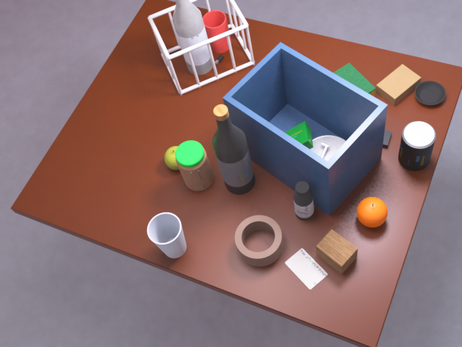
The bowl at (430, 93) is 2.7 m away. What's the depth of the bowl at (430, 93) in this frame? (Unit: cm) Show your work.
Distance ~ 270.0 cm, as given
No estimate is needed, so the answer is 270.0 cm.
